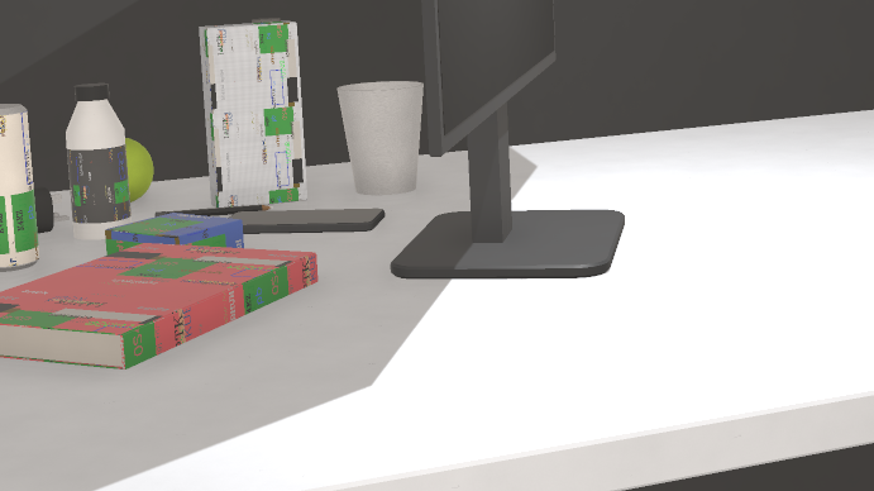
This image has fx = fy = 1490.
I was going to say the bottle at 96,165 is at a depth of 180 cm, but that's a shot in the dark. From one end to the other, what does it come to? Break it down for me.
Distance from the camera ~ 133.7 cm
Opposite edges: (91, 83), (103, 238)
Span in pixels = sqrt((103 - 91)**2 + (238 - 83)**2) = 155 px
True span = distance from the camera * span in pixels / focal length = 133.7 * 155 / 1490 = 13.9 cm
